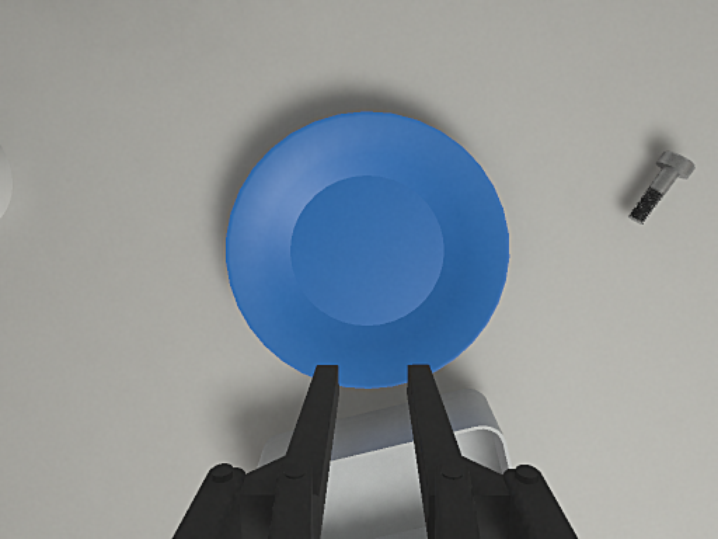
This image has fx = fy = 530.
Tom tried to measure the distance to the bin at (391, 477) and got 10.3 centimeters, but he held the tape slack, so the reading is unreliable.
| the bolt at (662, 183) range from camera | 35.8 centimeters. |
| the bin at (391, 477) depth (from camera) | 43.2 centimeters. |
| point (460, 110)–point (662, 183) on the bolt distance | 14.6 centimeters. |
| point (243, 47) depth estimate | 35.3 centimeters. |
